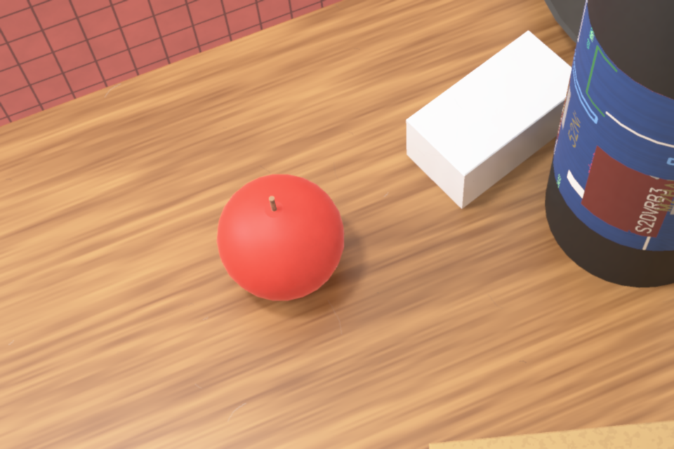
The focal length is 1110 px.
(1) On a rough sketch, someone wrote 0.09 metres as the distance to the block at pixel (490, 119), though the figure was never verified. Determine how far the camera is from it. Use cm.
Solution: Approx. 53.8 centimetres
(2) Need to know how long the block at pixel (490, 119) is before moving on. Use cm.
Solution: Approx. 8.8 centimetres
